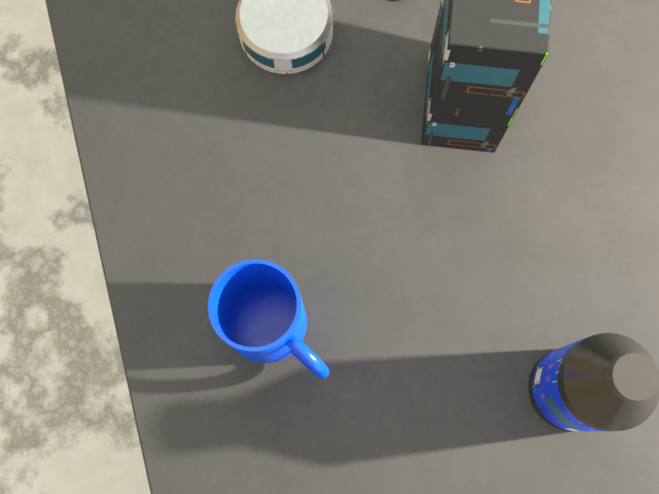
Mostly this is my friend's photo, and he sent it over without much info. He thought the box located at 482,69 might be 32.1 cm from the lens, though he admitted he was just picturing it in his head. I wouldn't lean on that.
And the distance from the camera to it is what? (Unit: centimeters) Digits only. 51.9
